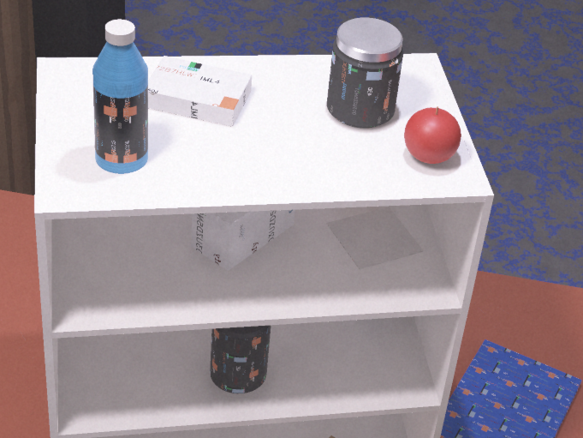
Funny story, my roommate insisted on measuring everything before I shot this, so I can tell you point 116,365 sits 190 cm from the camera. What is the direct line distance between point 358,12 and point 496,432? about 263 cm
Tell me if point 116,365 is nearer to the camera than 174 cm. nope
